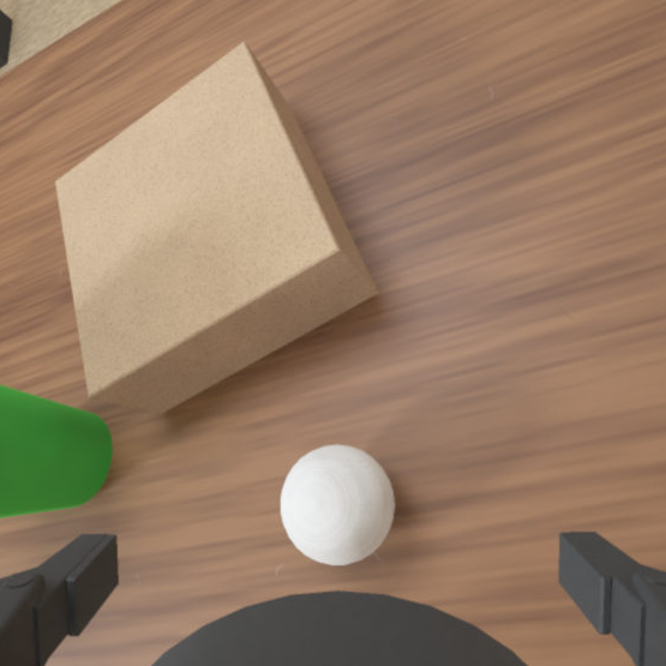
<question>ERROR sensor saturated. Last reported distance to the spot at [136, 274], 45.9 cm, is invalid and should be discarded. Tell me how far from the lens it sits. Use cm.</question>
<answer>23 cm</answer>
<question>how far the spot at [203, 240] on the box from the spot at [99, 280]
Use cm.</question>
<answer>6 cm</answer>
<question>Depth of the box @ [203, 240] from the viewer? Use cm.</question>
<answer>21.9 cm</answer>
